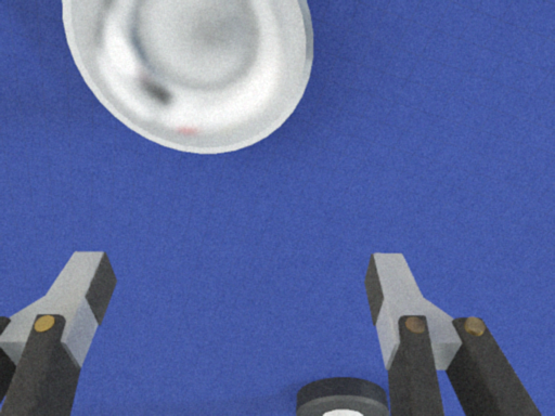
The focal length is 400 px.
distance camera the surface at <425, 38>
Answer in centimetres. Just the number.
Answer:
17.3
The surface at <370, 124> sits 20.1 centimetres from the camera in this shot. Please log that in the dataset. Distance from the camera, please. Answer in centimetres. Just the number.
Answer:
20.1
